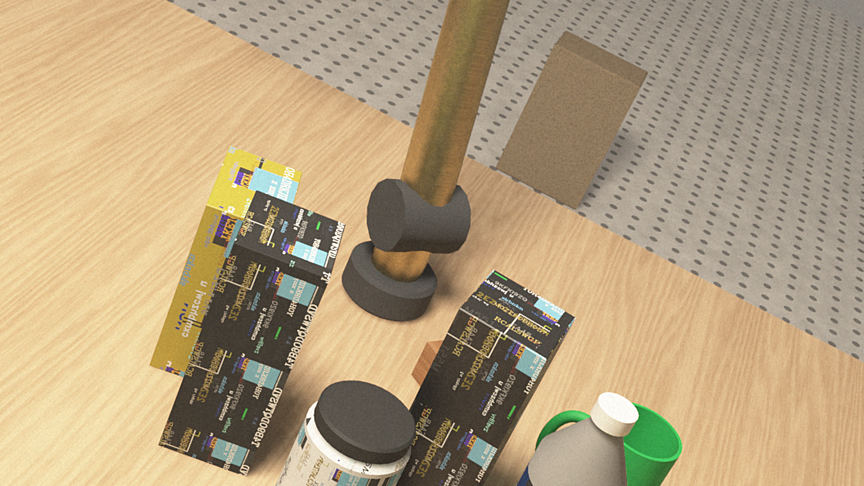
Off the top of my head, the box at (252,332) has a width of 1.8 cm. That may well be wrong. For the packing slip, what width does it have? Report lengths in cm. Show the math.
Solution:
Distance ≈ 94.4 cm
Opposite edges: (206, 317), (298, 352)
Apparent size = √((298 − 206)² + (352 − 317)²) = 98 px
Focal length ≈ 1350 px
True size = distance × apparent size / focal length = 94.4 × 98 / 1350 = 6.9 cm
